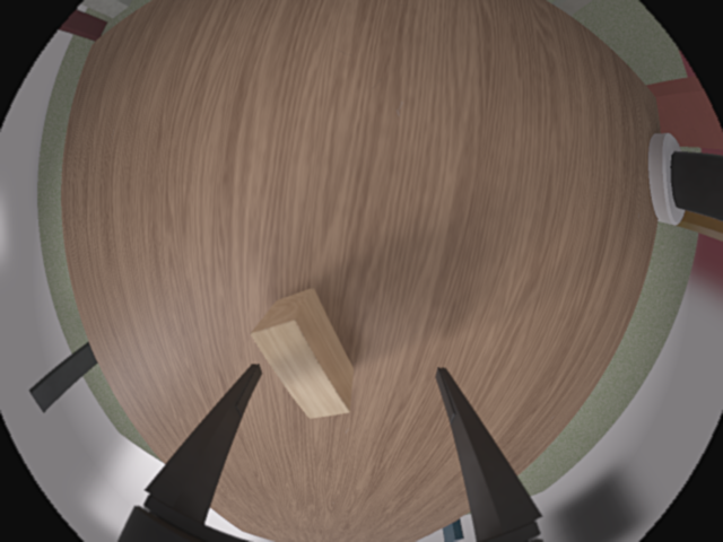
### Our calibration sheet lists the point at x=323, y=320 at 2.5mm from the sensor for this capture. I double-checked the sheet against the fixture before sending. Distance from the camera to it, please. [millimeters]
2.5mm can't be right. It looks like about 123mm.

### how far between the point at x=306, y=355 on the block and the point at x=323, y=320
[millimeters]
Roughly 28mm

